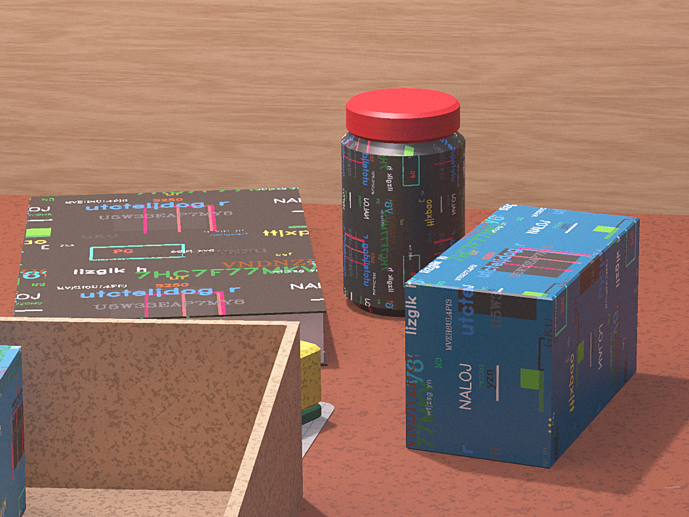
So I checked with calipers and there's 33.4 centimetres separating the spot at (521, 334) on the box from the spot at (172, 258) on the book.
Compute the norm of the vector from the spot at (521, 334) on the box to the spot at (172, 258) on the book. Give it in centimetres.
33.4
